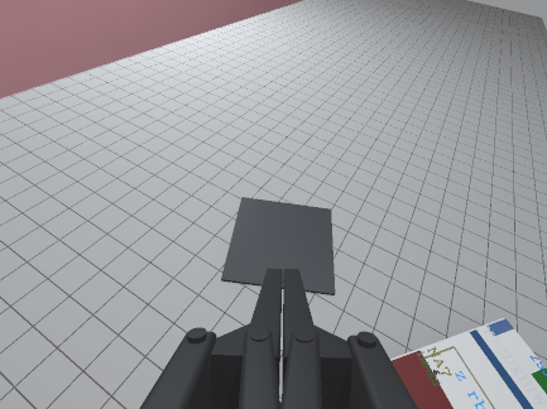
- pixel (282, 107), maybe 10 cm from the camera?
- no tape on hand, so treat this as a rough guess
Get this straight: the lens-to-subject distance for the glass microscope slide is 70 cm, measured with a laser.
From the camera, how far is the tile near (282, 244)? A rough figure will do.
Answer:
23 cm
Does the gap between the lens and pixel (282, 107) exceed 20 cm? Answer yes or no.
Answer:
Yes
